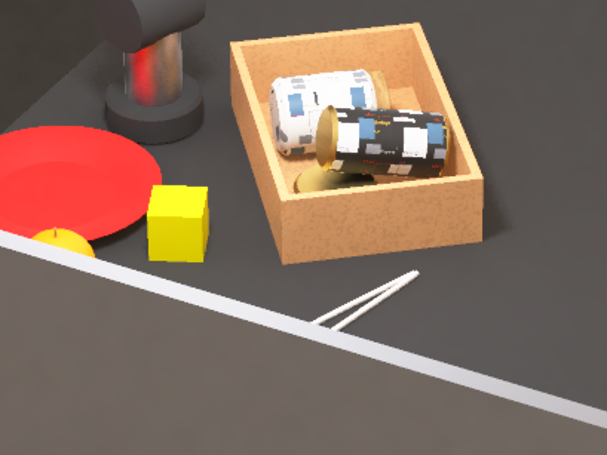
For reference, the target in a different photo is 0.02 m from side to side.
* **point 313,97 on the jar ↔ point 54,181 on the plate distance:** 0.28 m
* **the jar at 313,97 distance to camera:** 3.73 m
